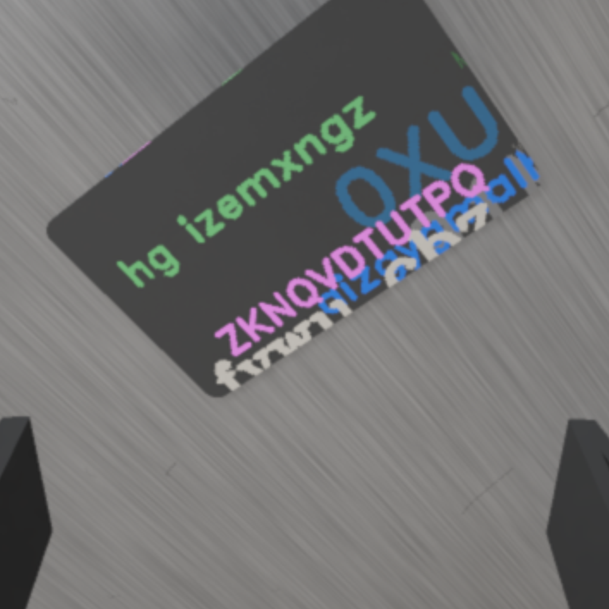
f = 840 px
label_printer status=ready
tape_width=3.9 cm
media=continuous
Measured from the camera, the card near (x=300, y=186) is 16.5 cm away.
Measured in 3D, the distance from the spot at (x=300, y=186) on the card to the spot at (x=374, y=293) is 2.9 cm.
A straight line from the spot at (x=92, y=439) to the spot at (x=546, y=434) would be 10.6 cm long.
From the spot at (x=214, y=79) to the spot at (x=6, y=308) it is 6.7 cm.
